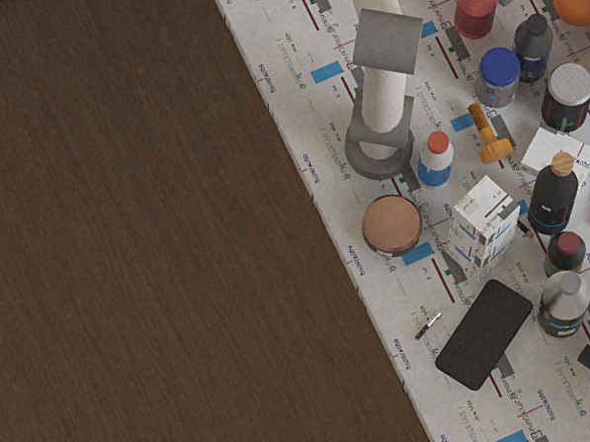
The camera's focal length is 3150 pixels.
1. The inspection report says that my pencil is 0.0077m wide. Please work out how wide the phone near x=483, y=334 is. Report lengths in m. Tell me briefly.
Approximately 0.07m.
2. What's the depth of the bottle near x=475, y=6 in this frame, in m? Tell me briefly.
Its depth is about 4.48m.
